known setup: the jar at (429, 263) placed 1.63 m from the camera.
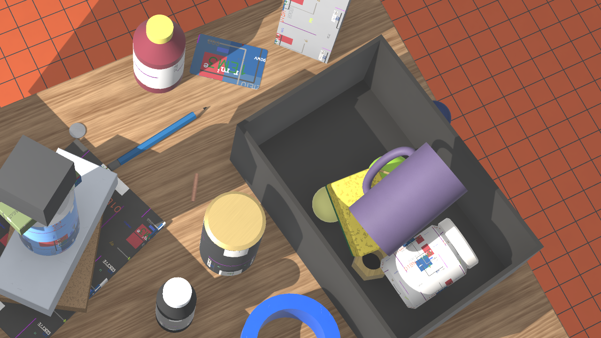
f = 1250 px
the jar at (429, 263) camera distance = 1.63 m.
